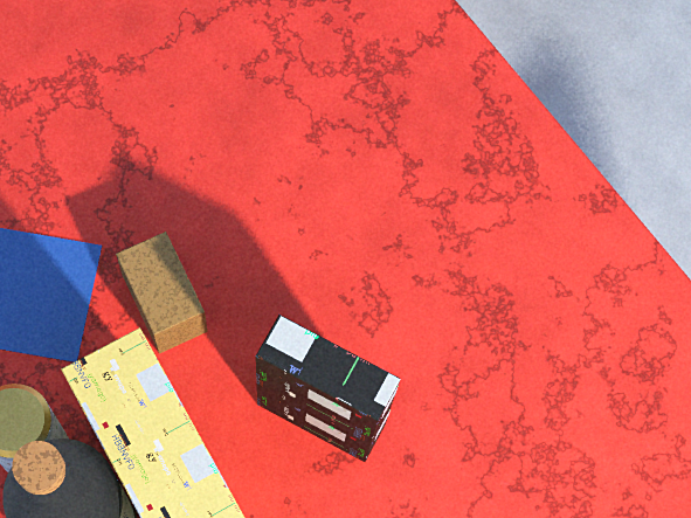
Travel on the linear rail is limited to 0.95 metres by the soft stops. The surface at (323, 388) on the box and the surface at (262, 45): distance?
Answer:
roughly 0.372 metres
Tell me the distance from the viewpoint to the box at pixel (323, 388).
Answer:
roughly 1.172 metres
